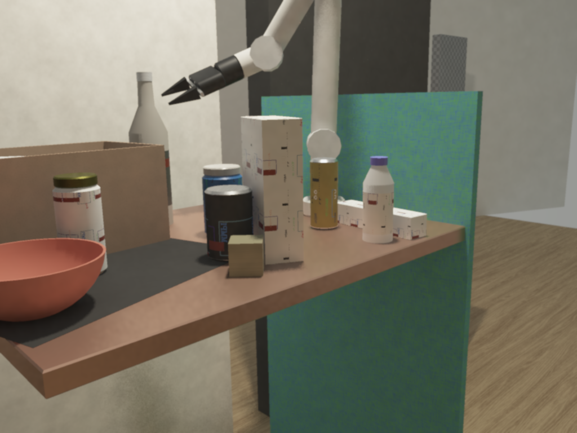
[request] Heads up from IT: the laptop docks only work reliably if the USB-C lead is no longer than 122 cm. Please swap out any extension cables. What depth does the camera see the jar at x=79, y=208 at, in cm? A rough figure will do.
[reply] Approximately 73 cm.
